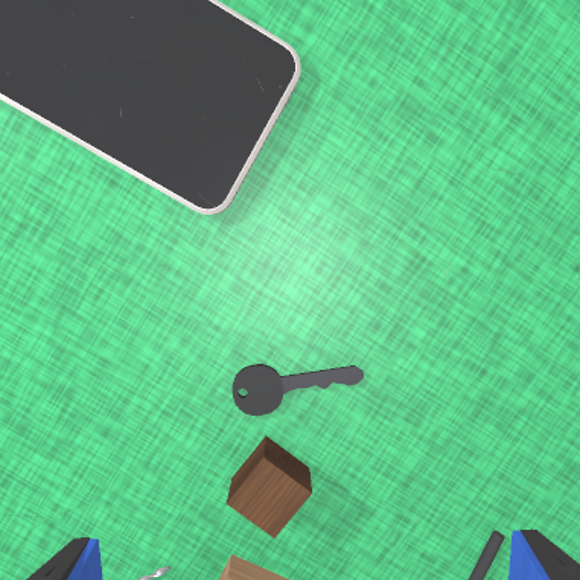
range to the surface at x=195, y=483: 23.9 centimetres
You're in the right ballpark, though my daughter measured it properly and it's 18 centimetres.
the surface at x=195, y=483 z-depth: 18 centimetres
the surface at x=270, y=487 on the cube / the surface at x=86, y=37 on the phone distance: 13.4 centimetres
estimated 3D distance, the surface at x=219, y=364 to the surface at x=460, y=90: 10.8 centimetres
